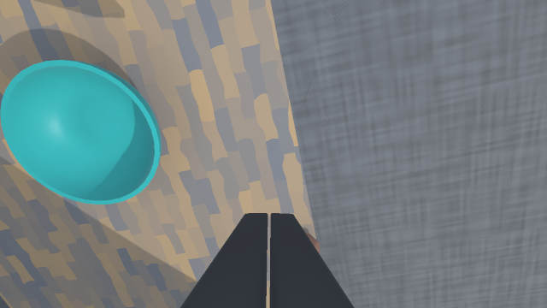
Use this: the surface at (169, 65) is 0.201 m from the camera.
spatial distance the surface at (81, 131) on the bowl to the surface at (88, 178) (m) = 0.032
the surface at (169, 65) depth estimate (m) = 0.201
